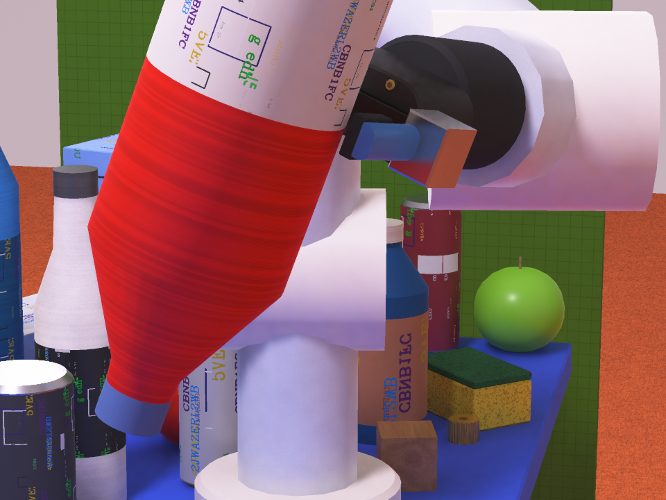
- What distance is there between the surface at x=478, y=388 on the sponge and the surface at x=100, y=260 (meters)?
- 0.734 m
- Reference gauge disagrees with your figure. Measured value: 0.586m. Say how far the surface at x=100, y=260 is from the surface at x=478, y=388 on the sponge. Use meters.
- 0.586 m
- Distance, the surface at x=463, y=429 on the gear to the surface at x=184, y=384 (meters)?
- 0.185 m
